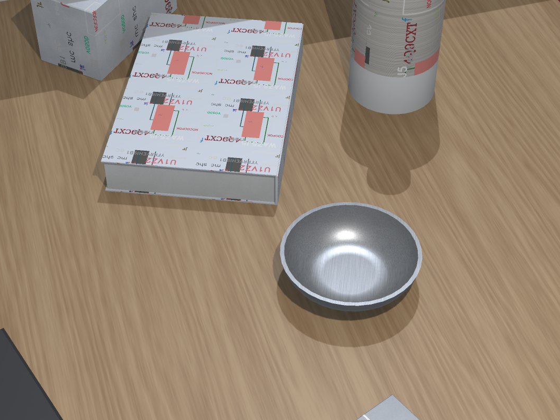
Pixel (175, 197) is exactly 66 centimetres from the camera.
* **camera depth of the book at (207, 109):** 68 centimetres
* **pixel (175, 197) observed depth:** 66 centimetres
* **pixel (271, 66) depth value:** 71 centimetres
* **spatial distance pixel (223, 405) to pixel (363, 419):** 7 centimetres
